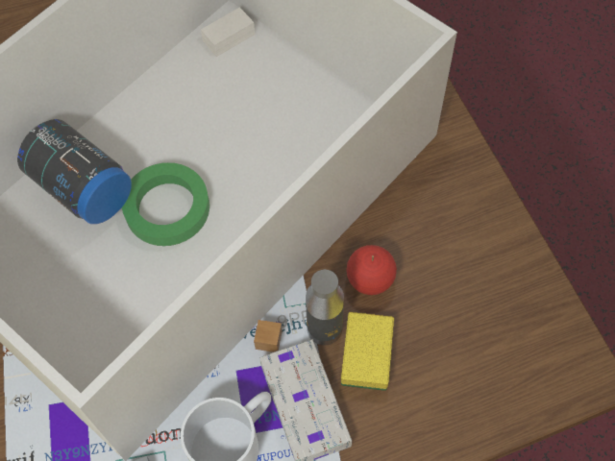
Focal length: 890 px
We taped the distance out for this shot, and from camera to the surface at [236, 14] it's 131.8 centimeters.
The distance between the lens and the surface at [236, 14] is 131.8 centimeters.
